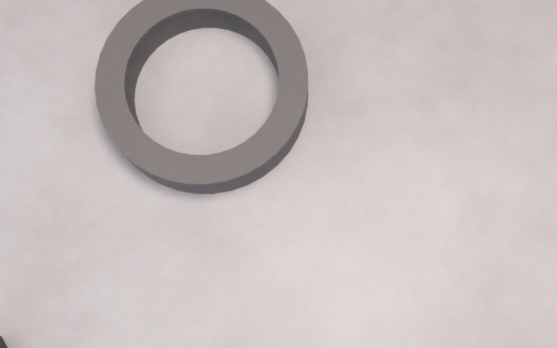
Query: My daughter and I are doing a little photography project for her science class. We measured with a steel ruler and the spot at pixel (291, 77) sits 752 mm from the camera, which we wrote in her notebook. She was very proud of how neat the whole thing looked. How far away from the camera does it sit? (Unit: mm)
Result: 752 mm.
